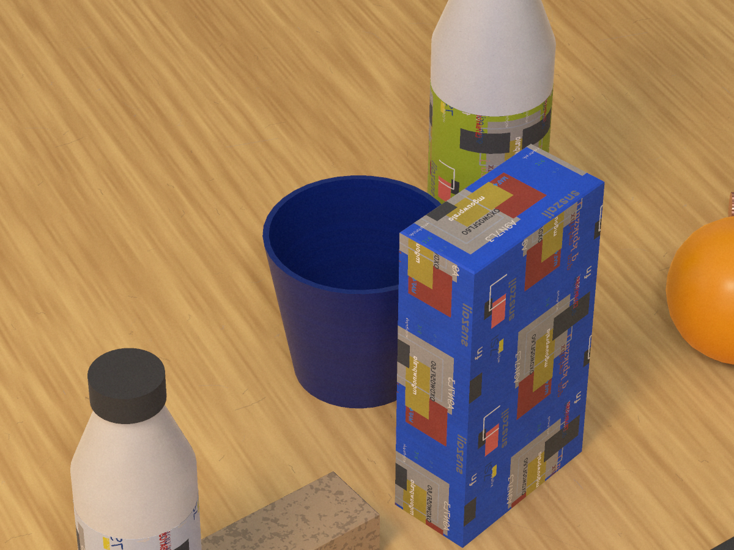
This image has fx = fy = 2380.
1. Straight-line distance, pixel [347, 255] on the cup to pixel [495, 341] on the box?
17.7 cm
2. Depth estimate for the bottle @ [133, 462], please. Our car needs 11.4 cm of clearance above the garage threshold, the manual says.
92.6 cm
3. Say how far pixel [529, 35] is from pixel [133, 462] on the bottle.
31.8 cm
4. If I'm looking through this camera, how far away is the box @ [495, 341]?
101.1 cm
